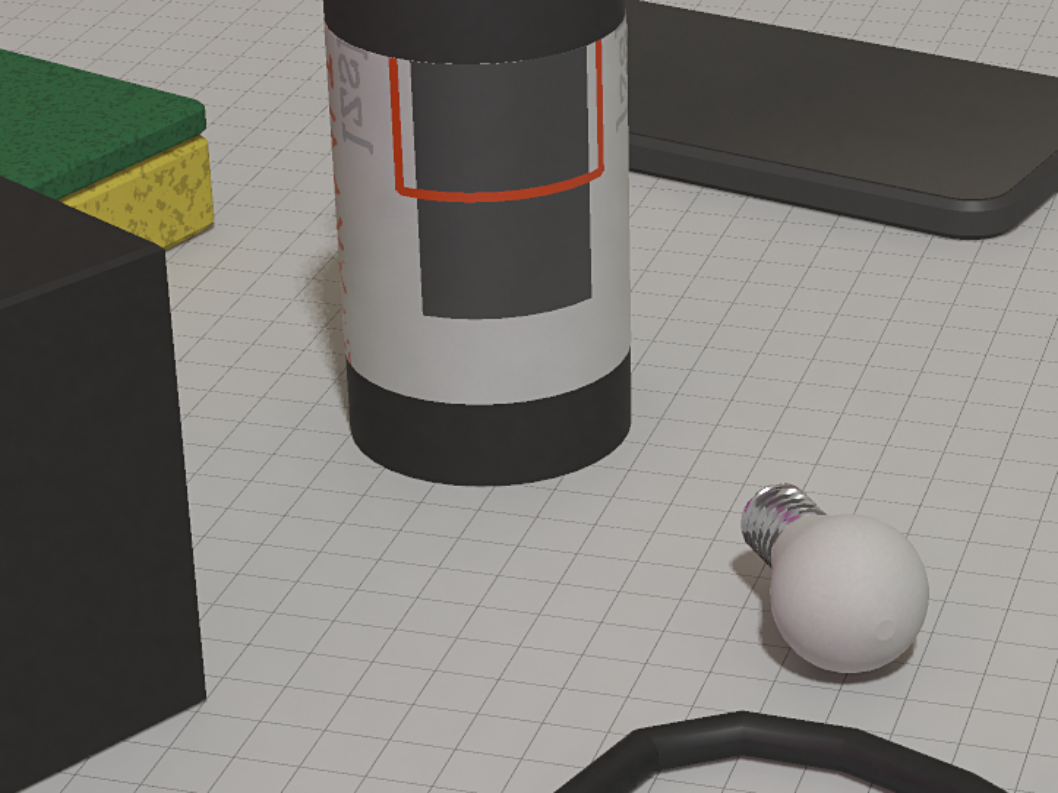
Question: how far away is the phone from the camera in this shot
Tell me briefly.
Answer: Close to 0.63 meters.

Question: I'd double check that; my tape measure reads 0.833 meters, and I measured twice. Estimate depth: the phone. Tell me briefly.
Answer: 0.833 meters from the camera.

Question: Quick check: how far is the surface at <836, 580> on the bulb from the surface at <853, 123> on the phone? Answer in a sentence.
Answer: I get 0.272 meters.

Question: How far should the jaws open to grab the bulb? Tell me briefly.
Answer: 0.029 meters

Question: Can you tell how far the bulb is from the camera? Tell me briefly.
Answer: Depth: 0.589 meters.

